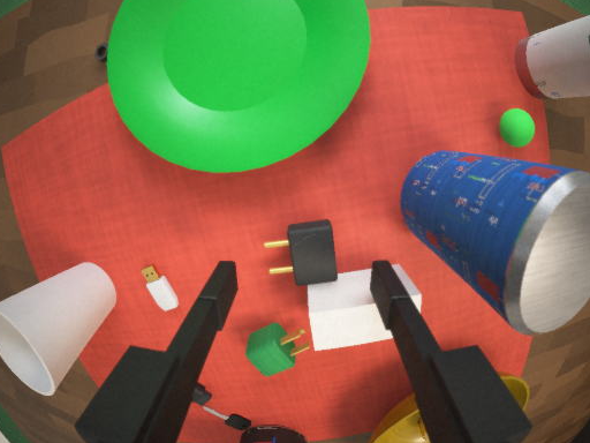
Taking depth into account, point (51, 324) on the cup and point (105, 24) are 0.217 m apart.
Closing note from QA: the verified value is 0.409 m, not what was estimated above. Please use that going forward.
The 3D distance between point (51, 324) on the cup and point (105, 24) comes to 0.409 m.
